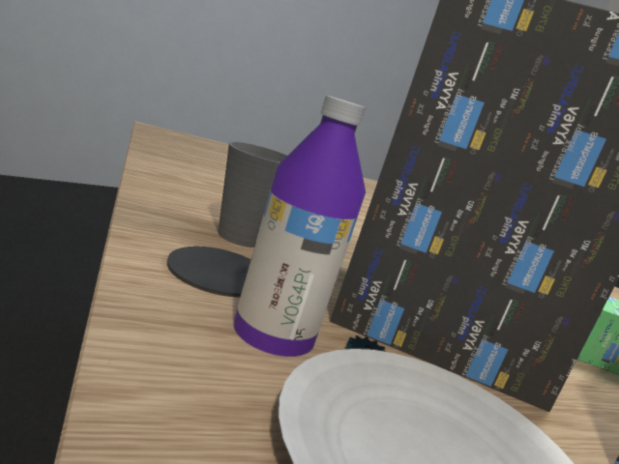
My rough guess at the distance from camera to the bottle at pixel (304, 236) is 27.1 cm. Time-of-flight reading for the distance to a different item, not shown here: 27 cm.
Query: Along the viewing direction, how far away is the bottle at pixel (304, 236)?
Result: 34.3 cm.
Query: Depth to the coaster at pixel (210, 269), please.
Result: 47.2 cm.
